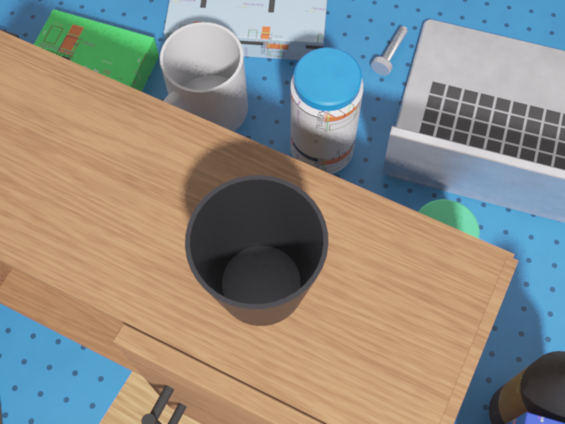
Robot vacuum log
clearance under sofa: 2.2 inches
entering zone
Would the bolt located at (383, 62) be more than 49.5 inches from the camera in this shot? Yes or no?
no
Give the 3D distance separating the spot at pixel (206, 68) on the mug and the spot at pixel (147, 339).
18.2 inches
